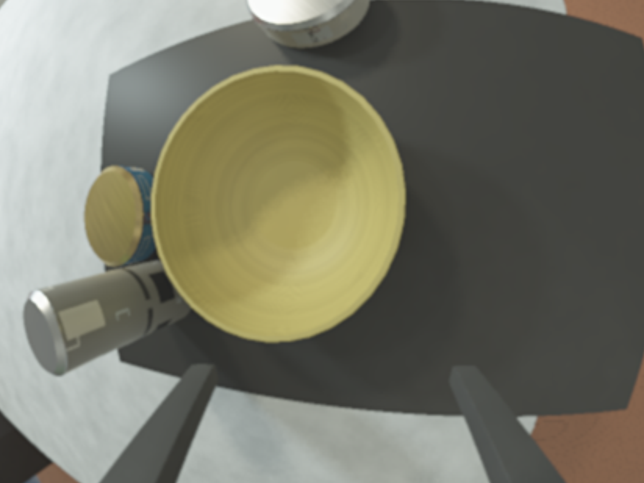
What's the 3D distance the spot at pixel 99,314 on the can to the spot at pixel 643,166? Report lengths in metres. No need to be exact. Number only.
0.38
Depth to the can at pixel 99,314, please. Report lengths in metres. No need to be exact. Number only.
0.16
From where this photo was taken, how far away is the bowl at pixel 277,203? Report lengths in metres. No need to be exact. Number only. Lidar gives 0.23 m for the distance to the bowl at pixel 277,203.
0.23
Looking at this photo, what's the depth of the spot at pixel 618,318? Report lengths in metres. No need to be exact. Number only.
0.17
